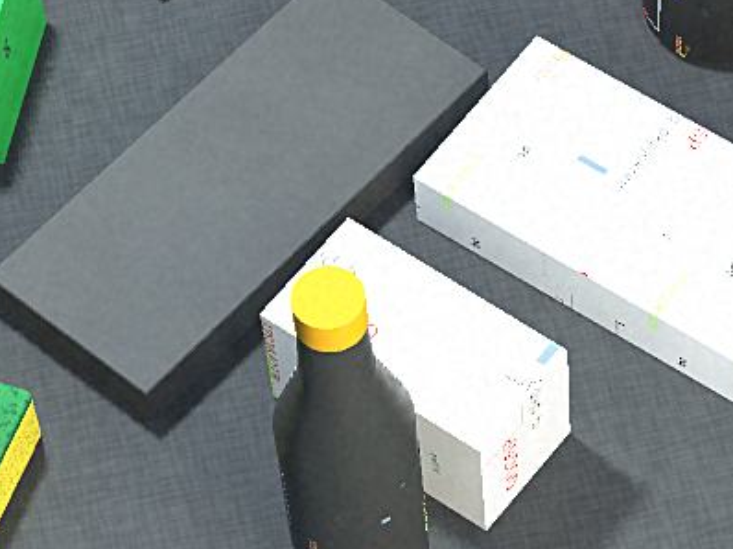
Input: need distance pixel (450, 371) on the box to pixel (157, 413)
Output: 0.16 m
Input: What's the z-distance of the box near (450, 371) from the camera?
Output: 1.59 m
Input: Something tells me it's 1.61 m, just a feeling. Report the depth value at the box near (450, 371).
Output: 1.59 m
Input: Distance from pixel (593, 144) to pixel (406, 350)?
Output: 0.16 m
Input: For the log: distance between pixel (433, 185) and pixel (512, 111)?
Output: 0.06 m
